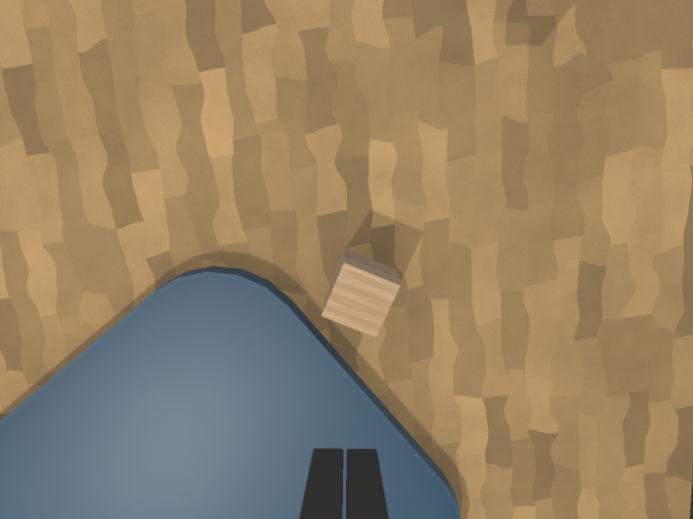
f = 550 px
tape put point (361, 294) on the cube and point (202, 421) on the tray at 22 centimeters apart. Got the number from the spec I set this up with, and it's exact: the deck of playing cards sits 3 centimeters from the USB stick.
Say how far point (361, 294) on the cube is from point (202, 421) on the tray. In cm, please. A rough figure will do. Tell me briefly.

Using the given value, 22 centimeters.

